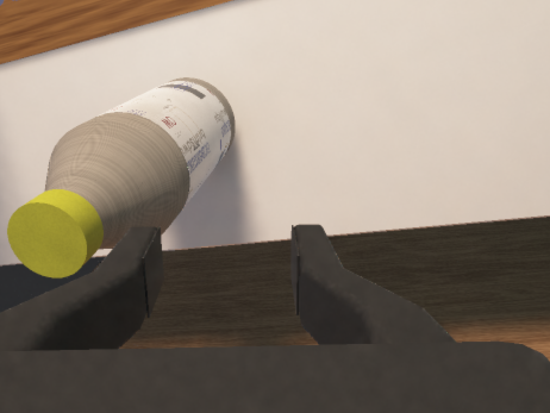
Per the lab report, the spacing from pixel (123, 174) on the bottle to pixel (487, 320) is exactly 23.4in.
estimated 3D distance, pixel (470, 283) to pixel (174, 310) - 19.3in
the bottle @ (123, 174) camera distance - 11.2in
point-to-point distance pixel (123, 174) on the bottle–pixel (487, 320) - 23.4in
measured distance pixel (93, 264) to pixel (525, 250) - 62.3in
